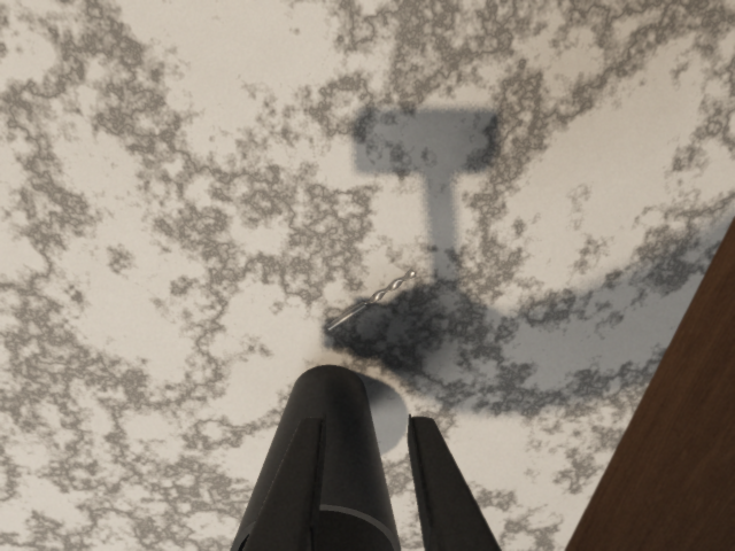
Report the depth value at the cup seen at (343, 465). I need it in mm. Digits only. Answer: 163
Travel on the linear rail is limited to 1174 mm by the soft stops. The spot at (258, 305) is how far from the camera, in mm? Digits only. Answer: 225
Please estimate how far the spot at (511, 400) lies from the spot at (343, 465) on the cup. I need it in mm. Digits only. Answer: 147
